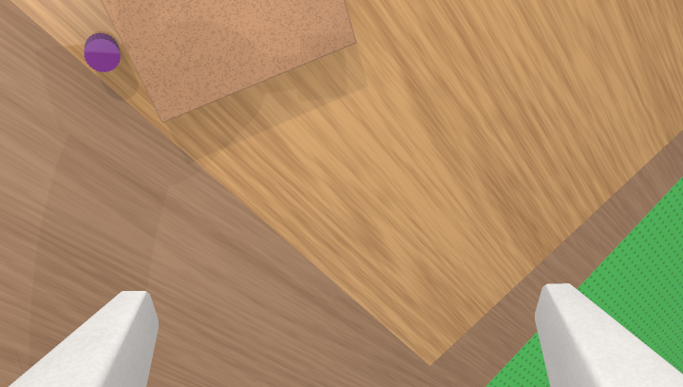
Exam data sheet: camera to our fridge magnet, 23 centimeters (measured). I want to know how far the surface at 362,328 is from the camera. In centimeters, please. ~44.1 cm.
